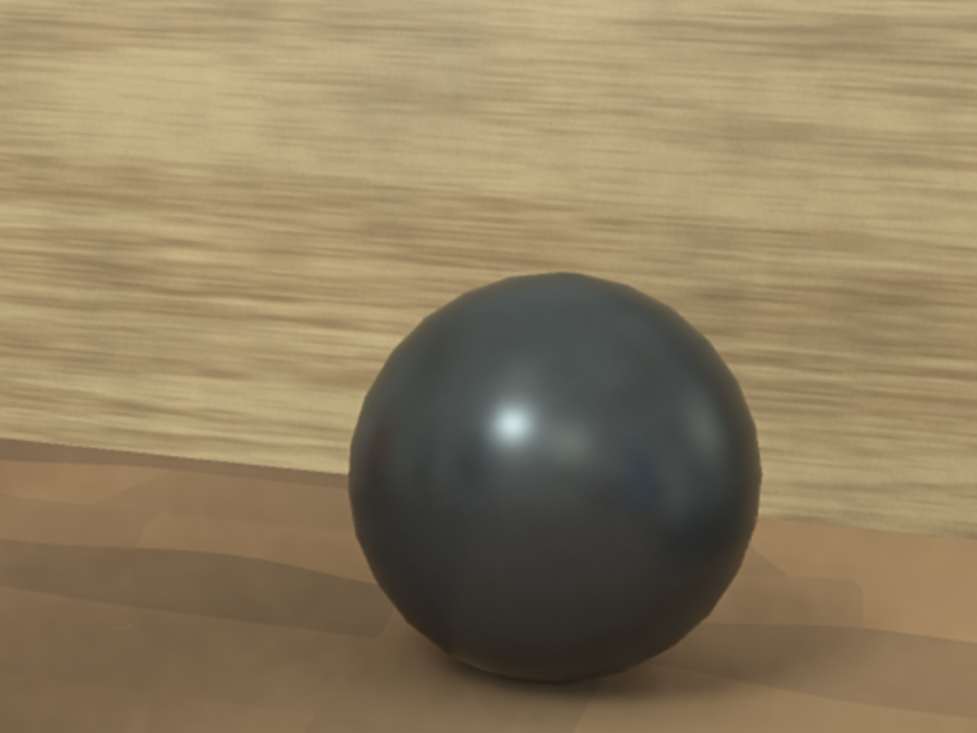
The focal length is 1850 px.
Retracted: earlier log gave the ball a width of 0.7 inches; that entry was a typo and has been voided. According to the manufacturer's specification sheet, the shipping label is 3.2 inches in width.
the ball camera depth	10.6 inches
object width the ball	2.5 inches
